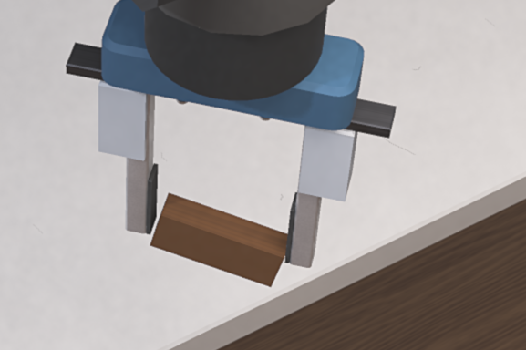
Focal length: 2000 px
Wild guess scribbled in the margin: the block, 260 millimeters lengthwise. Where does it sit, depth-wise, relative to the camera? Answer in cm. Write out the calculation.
True span ≈ 5.7 cm
Endpoints: (158, 218), (281, 261)
Span in pixels = √((281 - 158)² + (261 - 218)²) = 130 px
Depth = focal length · true span / span in pixels = 2000 · 5.7 / 130 = 87.7 cm
